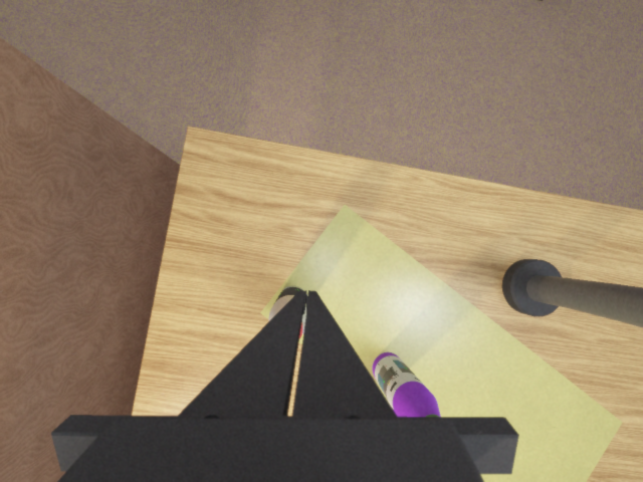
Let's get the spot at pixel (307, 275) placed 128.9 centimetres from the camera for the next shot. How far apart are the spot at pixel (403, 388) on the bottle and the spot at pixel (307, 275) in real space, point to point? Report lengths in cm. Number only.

19.2

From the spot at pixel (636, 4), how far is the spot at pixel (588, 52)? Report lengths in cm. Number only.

43.4

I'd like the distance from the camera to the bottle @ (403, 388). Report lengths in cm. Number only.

30.1

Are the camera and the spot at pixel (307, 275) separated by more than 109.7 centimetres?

no

